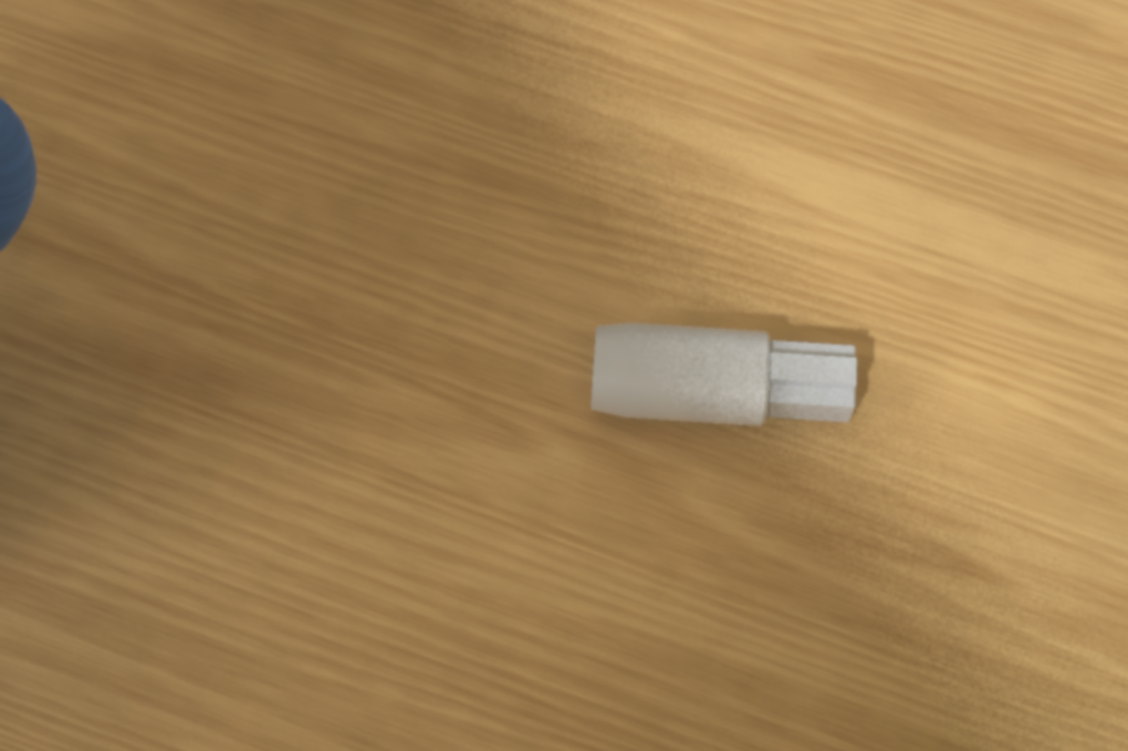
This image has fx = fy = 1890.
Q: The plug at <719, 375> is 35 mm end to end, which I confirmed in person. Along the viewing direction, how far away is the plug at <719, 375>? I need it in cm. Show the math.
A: Real size ~ 3.5 cm (given)
Edges: (595, 367), (854, 384)
Size in the image = sqrt((854 - 595)**2 + (384 - 367)**2) = 260 px
Depth = focal length * real size / size in the image = 1890 * 3.5 / 260 = 25.4 cm
